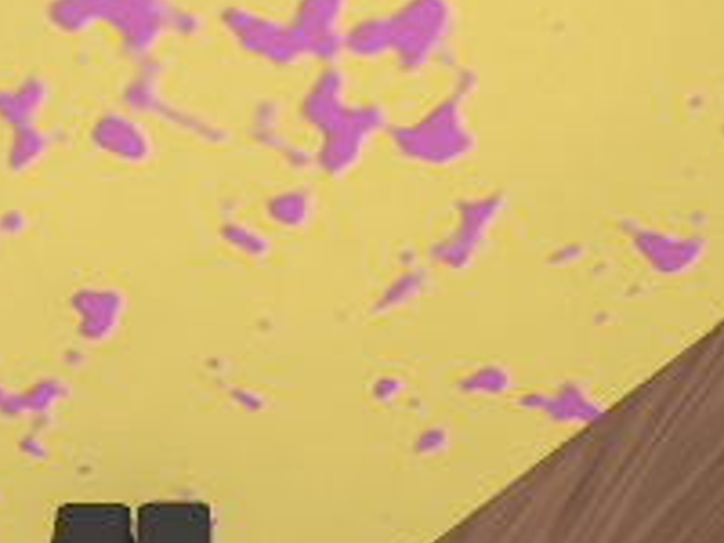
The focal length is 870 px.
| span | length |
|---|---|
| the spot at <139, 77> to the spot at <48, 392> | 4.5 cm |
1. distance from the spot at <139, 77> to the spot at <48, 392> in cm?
The answer is 4.5 cm.
